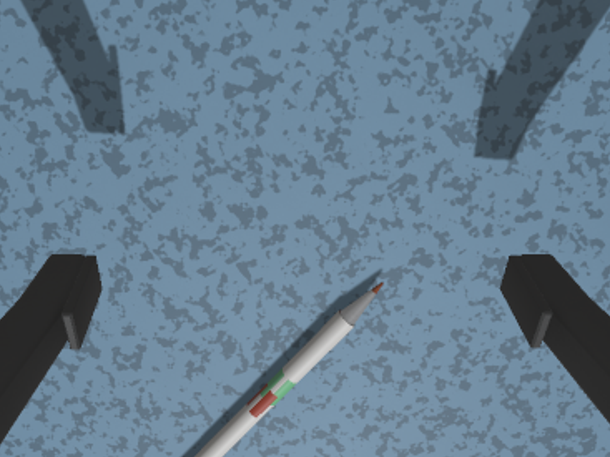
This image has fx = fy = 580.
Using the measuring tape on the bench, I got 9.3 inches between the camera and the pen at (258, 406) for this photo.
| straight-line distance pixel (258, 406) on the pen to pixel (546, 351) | 4.7 inches. |
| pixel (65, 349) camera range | 9.3 inches. |
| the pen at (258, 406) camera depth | 9.3 inches. |
